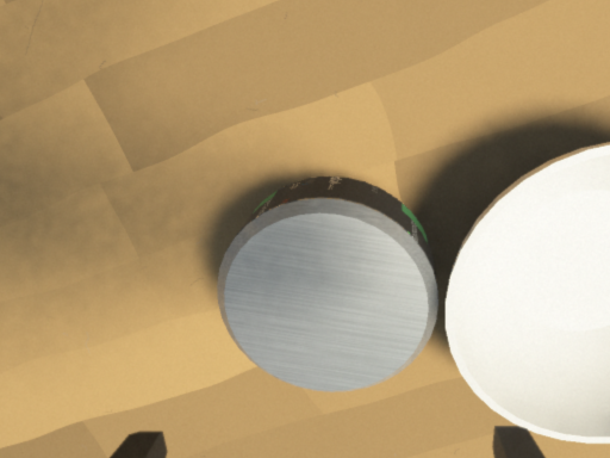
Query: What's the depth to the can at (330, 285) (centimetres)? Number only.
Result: 19
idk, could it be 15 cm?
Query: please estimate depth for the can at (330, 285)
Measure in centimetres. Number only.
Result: 19
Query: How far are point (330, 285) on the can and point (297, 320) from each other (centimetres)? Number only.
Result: 2
